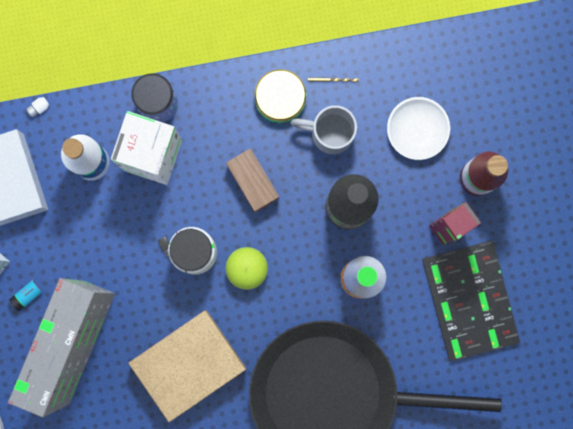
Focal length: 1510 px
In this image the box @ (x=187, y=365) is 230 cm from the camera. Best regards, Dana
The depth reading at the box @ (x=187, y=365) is 230 cm.
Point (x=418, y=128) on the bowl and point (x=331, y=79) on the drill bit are 16 cm apart.
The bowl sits 237 cm from the camera.
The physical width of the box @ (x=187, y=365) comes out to 14 cm.
